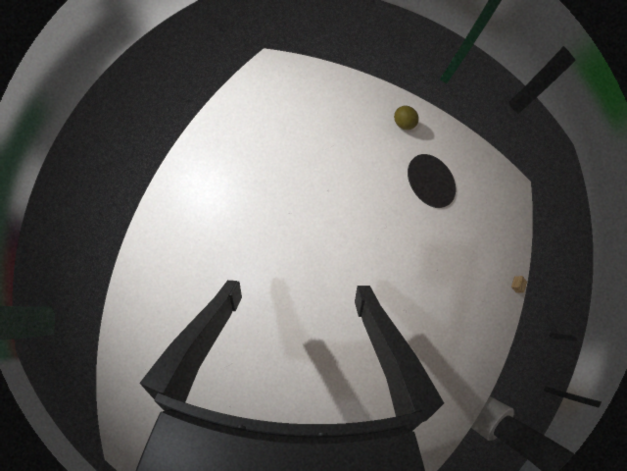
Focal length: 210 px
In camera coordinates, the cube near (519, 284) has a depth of 248 millimeters.
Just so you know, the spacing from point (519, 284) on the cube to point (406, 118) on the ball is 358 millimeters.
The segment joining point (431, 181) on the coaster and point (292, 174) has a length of 215 millimeters.
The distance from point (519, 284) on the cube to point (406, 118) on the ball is 358 millimeters.
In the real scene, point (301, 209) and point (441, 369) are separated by 322 millimeters, point to point.
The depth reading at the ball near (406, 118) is 277 millimeters.
